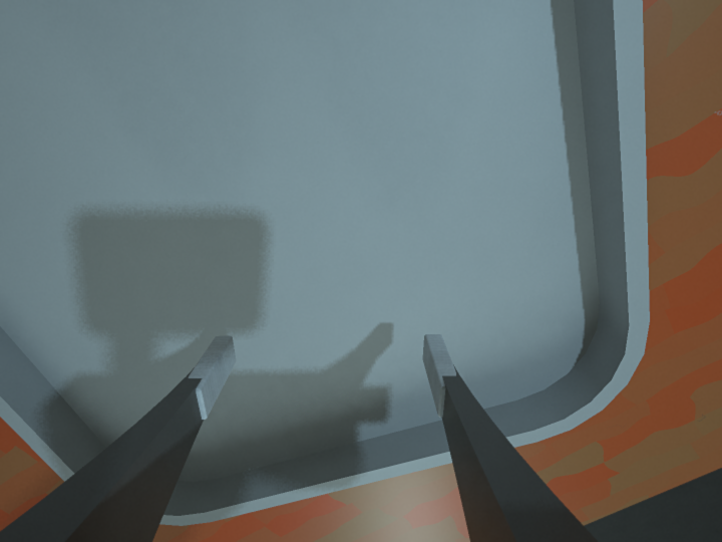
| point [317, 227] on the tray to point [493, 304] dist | 7.7 cm. |
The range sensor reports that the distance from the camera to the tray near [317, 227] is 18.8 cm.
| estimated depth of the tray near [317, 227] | 18.8 cm. |
